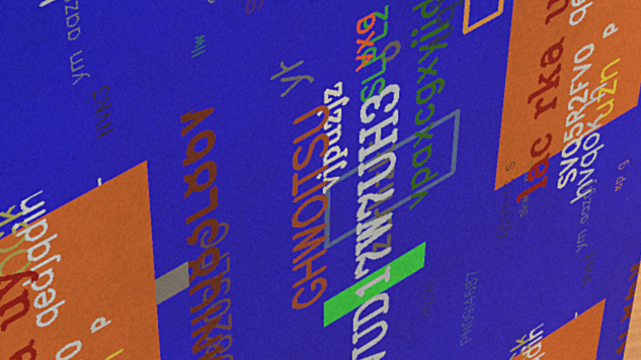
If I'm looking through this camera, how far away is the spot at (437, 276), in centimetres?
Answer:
35cm
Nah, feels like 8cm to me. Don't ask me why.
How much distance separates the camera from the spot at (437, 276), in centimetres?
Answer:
35cm
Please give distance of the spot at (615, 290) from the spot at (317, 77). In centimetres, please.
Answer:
12cm
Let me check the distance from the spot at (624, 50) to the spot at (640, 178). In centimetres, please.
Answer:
4cm
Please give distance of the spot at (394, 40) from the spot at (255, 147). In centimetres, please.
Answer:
3cm
